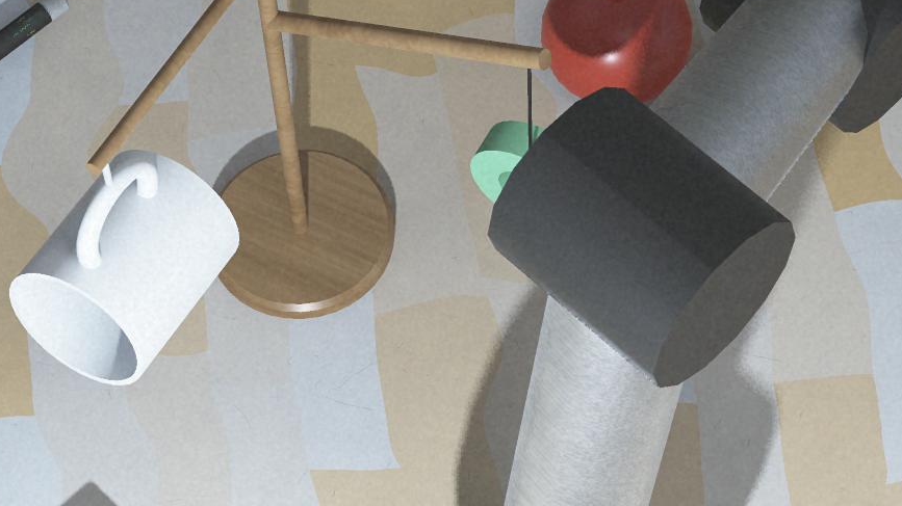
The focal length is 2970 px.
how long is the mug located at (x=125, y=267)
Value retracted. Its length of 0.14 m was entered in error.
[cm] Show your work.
Depth ≈ 138.2 cm
Edges: (54, 356), (198, 176)
Size in the image = sqrt((198 - 54)^2 + (356 - 176)^2) = 231 px
Real size = depth * size in the image / focal length = 138.2 * 231 / 2970 = 10.7 cm
